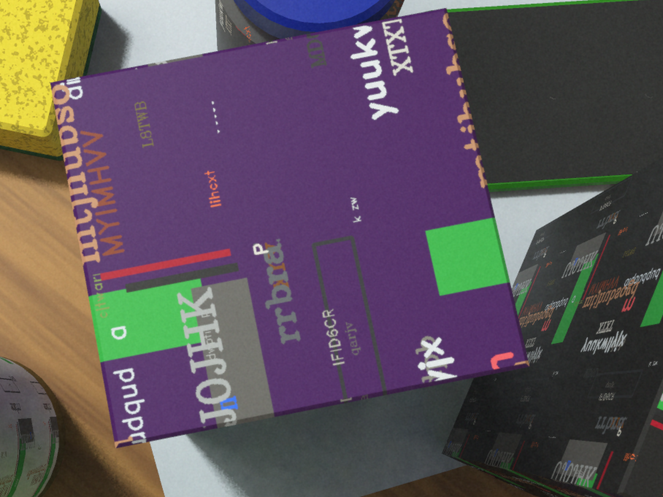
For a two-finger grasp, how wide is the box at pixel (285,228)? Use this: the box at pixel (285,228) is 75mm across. That's given as 75mm.
